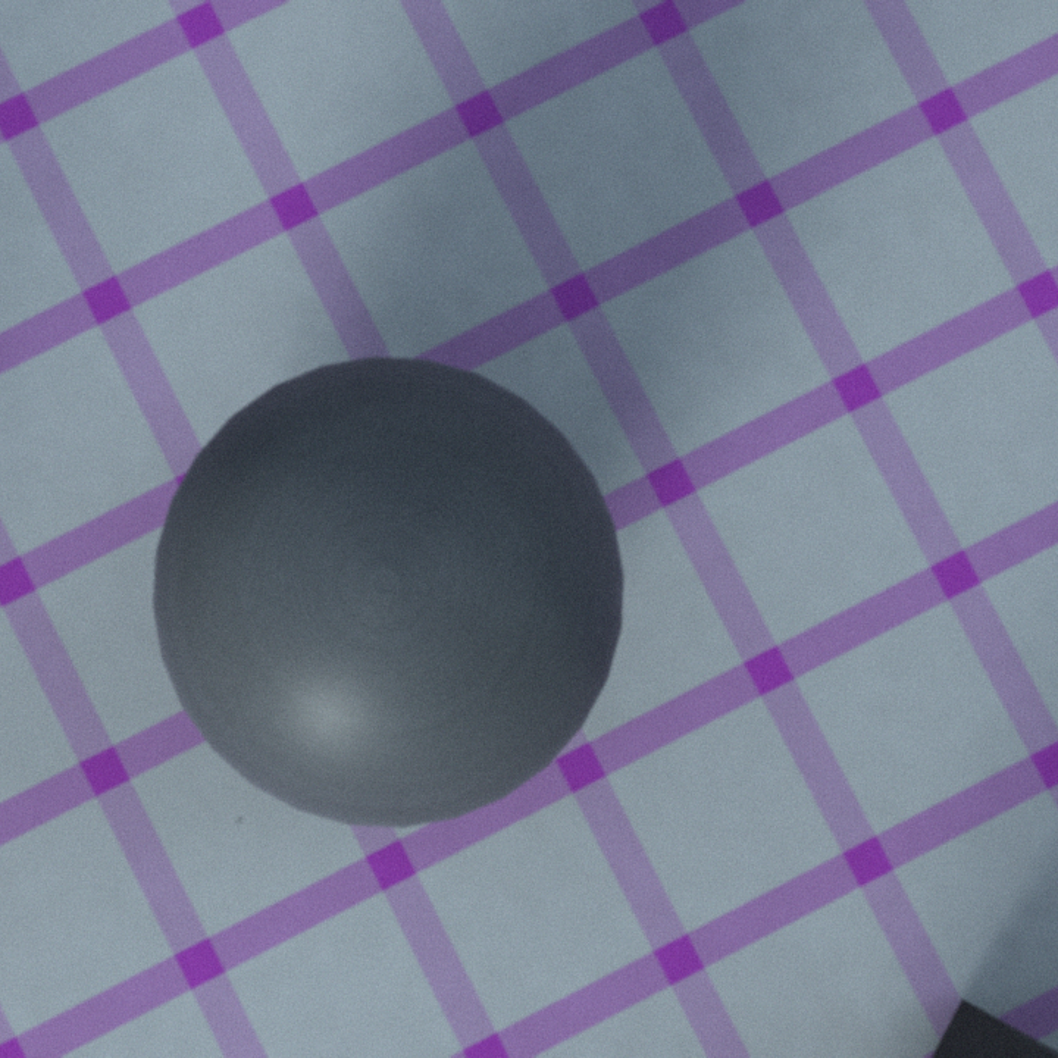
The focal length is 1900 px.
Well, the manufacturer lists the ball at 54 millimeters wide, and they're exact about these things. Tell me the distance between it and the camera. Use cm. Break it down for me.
Real size = 5.4 cm (as stated)
Edge pixels: (158, 630), (619, 553)
Size in pixels = sqrt((619 - 158)**2 + (630 - 553)**2) = 467 px
Depth = focal length * real size / size in pixels = 1900 * 5.4 / 467 = 22.0 cm
